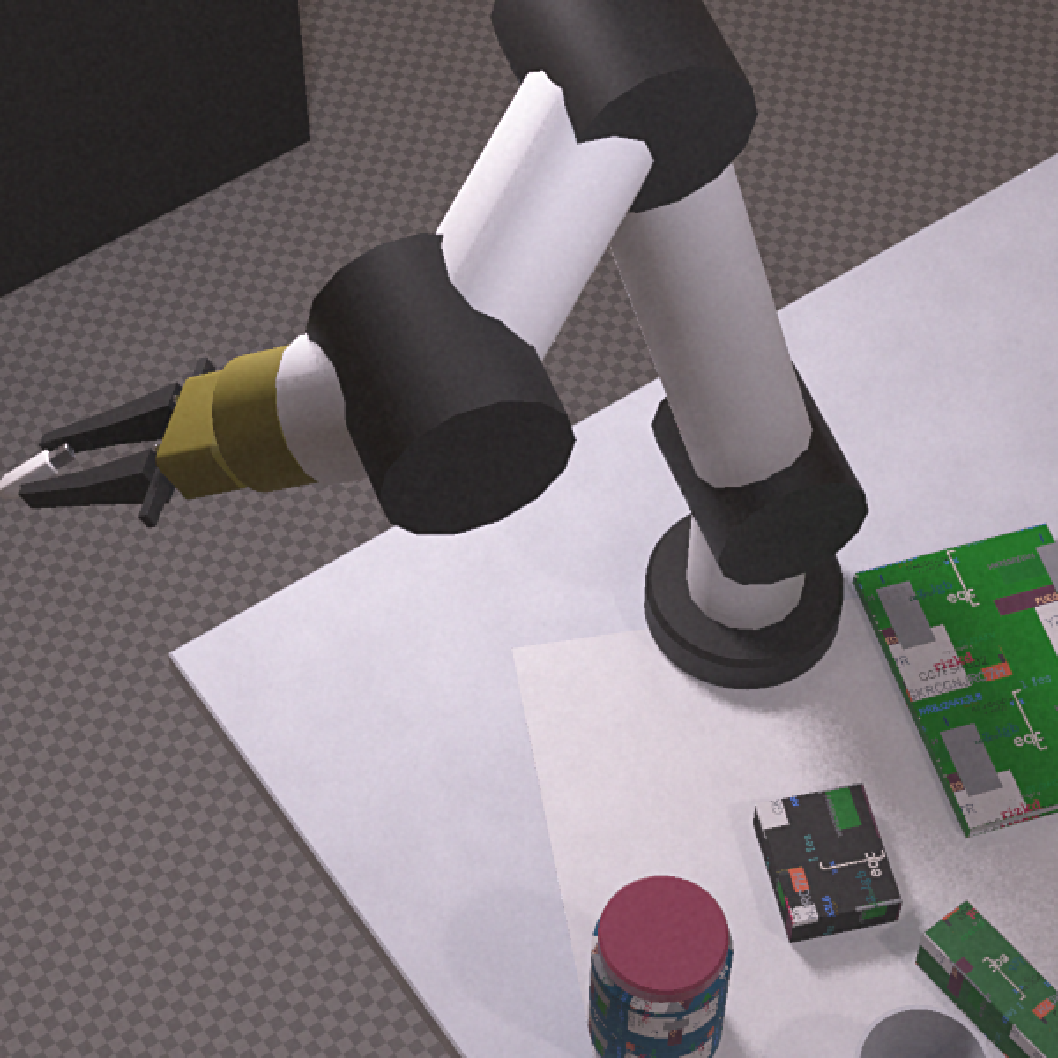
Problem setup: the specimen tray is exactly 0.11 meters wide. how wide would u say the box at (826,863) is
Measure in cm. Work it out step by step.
Depth: about 178.9 cm
Edge pixels: (771, 879), (882, 845)
Span in pixels = sqrt((882 - 771)^2 + (879 - 845)^2) = 116 px
Focal length: about 2870 px
True span = depth * span in pixels / focal length = 178.9 * 116 / 2870 = 7.2 cm
